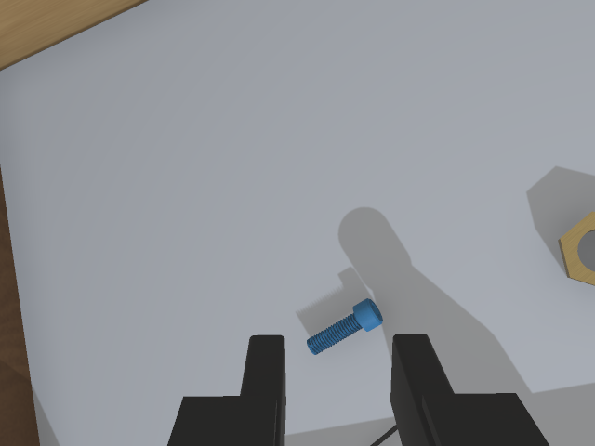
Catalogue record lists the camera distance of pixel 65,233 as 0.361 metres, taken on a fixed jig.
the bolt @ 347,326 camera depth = 0.282 metres.
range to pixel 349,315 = 0.286 metres.
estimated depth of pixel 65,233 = 0.361 metres.
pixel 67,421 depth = 0.348 metres.
